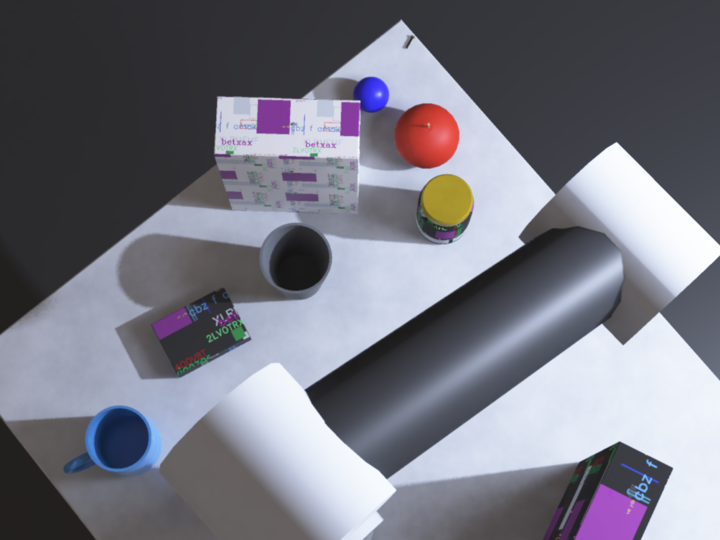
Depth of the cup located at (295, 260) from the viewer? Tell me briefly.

Depth: 1715 mm.

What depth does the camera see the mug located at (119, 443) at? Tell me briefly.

I'd estimate 1671 mm.

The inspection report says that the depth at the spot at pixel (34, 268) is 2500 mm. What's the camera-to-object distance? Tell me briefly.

2500 mm.

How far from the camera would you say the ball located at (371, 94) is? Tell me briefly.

Depth: 1730 mm.

